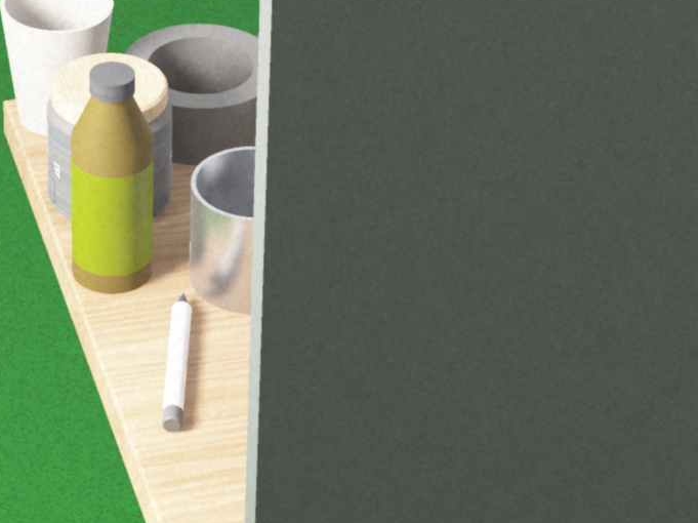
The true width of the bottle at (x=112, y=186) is 0.05 m.
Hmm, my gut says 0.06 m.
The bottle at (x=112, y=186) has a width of 0.05 m.
